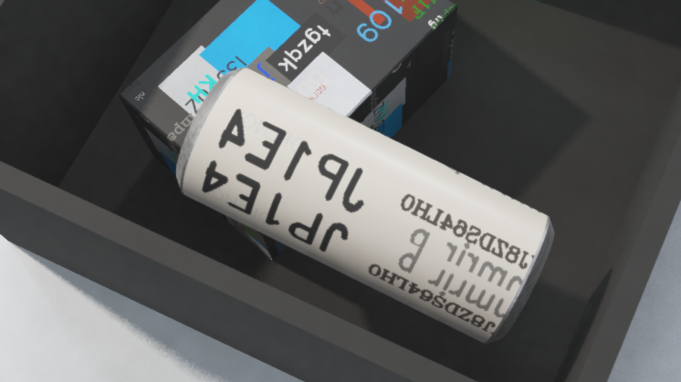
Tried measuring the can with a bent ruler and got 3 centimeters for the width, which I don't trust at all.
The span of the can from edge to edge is 5.1 centimeters.
